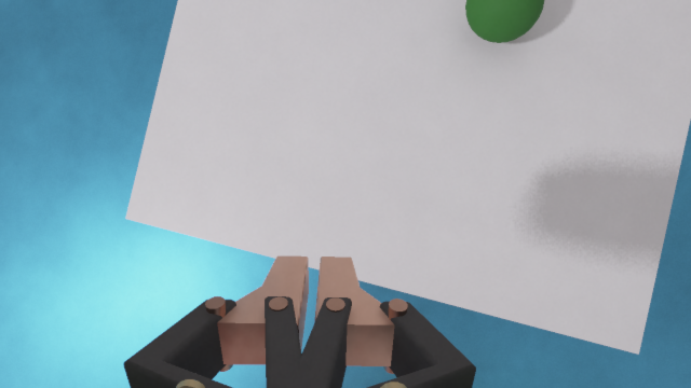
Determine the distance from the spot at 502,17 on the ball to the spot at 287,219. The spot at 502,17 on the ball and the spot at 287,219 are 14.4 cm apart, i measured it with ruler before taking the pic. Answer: It's 14.4 cm, as stated.
